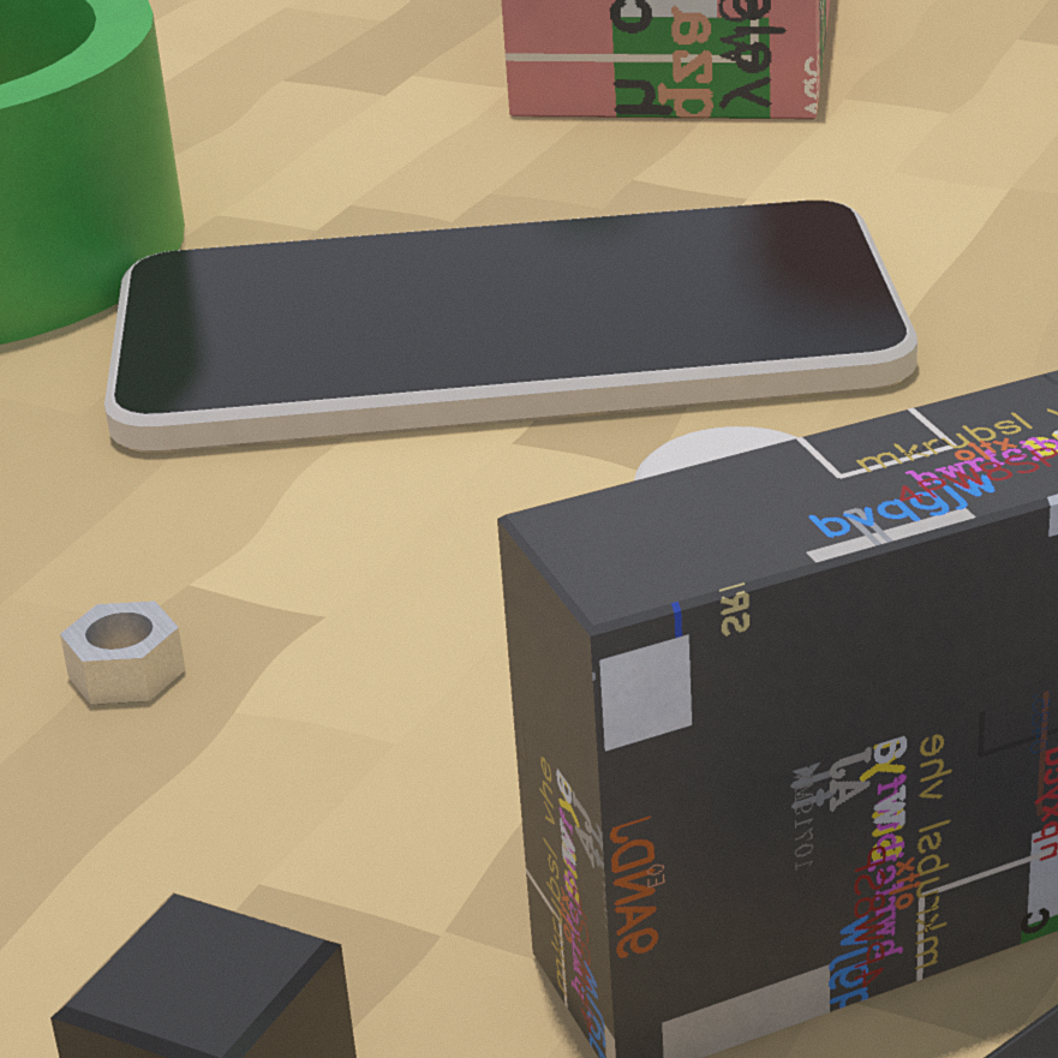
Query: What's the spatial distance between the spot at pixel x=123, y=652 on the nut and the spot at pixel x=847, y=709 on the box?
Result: 13.8 centimeters
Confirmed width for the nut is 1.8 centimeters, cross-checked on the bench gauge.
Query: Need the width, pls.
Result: 1.8 centimeters
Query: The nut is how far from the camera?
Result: 38.7 centimeters
